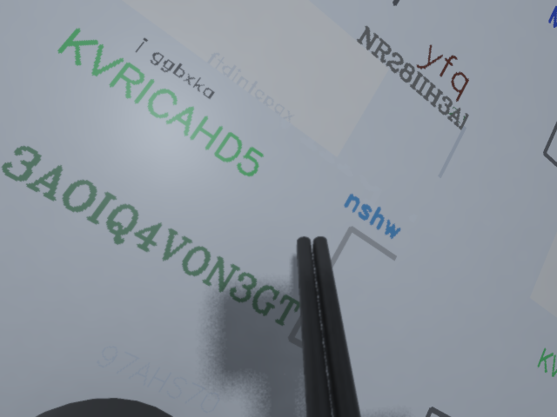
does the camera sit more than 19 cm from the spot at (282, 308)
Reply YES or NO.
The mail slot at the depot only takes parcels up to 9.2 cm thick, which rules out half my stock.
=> NO
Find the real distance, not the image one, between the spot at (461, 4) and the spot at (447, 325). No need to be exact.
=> 20 cm
